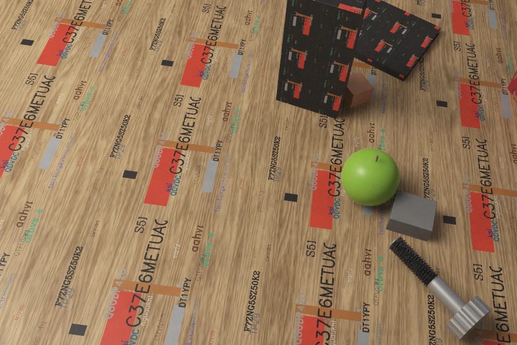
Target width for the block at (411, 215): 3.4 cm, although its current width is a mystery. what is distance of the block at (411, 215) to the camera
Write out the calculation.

Actual size ≈ 5.3 cm
Opposite edges: (390, 209), (434, 222)
Size in pixels = sqrt((434 - 390)^2 + (222 - 209)^2) = 46 px
Focal length ≈ 600 px
Distance from the camera = focal length * actual size / size in pixels = 600 * 5.3 / 46 = 69.1 cm
